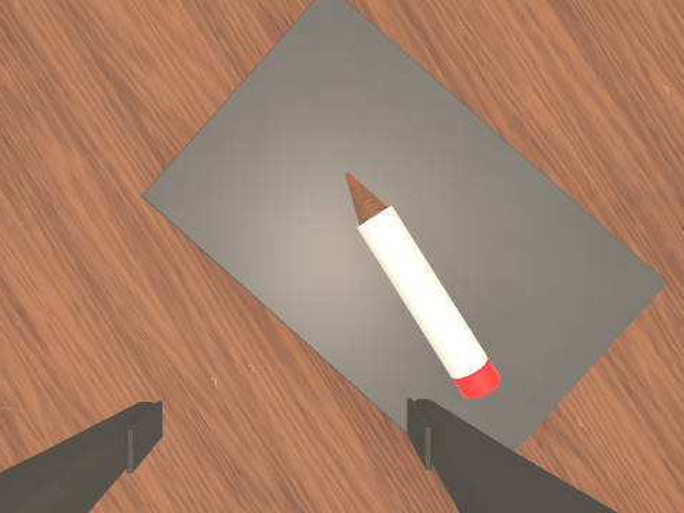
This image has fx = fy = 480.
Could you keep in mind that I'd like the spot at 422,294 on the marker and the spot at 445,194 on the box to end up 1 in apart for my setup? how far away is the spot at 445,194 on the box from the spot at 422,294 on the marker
2 in
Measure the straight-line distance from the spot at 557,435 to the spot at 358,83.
8 in
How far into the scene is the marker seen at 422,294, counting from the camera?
7 in
